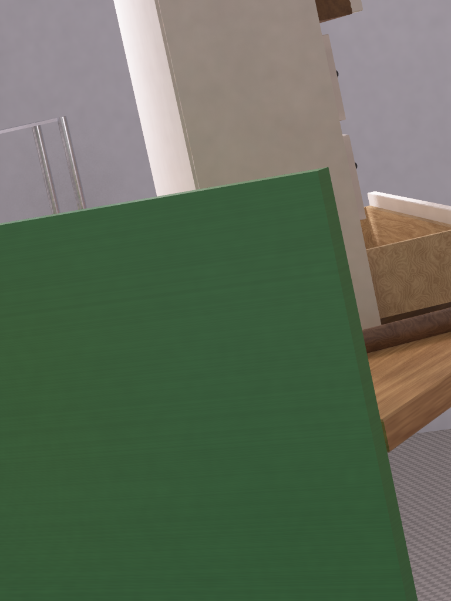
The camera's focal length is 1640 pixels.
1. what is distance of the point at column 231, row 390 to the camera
Roughly 1.43 m
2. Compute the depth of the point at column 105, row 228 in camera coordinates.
Roughly 1.45 m
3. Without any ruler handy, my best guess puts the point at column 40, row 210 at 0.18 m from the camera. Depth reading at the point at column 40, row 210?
Roughly 5.21 m
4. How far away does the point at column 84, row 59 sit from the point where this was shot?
Roughly 5.06 m
